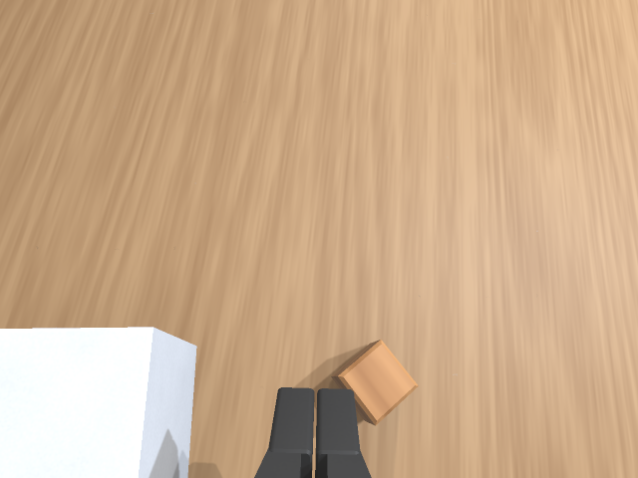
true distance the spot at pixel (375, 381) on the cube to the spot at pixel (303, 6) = 20 centimetres
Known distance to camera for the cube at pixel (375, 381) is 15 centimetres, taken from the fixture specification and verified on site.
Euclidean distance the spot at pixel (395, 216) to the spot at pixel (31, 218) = 16 centimetres
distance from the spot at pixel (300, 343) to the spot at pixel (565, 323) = 12 centimetres
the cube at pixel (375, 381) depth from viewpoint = 15 centimetres
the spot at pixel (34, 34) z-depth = 21 centimetres
